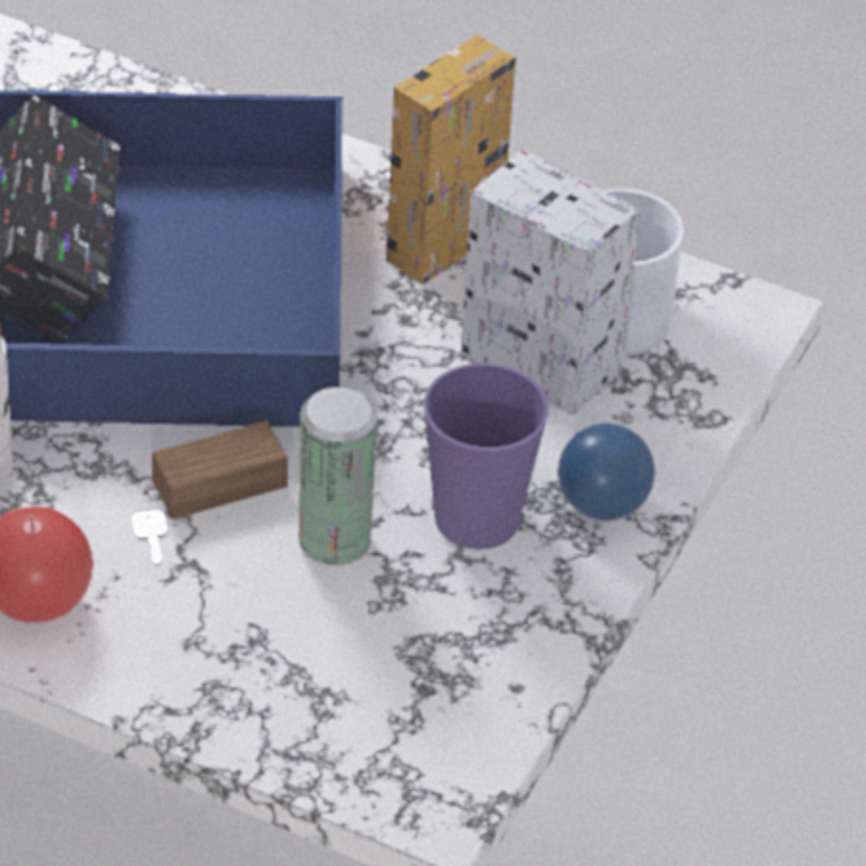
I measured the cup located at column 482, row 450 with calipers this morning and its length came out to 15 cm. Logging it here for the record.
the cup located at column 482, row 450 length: 15 cm
